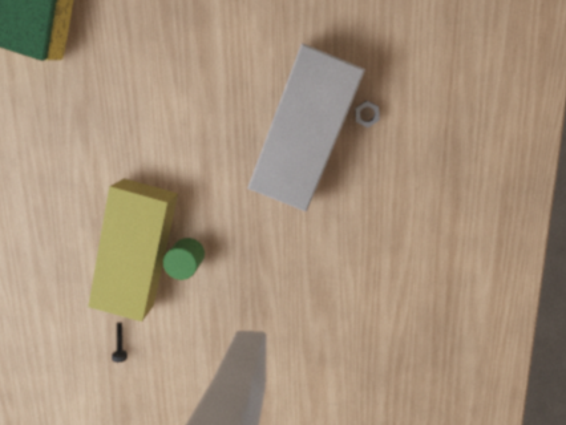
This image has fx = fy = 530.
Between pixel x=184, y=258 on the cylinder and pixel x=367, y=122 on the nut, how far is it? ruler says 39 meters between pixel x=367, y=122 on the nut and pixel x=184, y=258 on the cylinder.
It looks closer to 0.164 meters, so I'd double-check that 39 meters.
